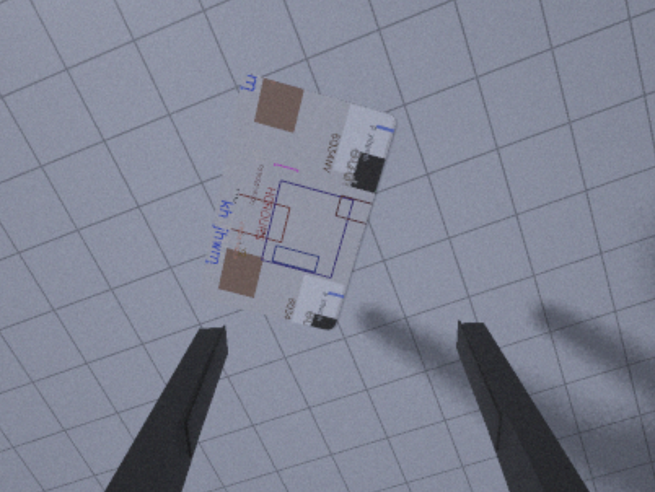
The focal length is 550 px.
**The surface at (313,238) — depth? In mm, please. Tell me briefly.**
204 mm.

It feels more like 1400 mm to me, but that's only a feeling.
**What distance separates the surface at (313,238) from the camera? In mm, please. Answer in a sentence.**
It's 204 mm away.

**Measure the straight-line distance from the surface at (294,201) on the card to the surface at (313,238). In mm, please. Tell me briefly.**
About 16 mm, straight-line.

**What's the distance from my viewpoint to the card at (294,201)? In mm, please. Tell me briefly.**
199 mm.

